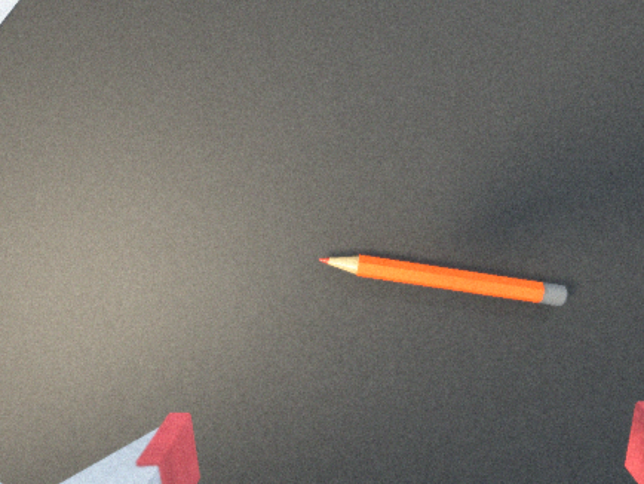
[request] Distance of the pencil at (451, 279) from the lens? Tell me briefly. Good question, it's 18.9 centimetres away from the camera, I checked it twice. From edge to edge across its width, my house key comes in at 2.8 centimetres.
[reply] Using the given value, 18.9 centimetres.
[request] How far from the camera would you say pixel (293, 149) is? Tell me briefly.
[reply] The camera is 19.3 centimetres from pixel (293, 149).
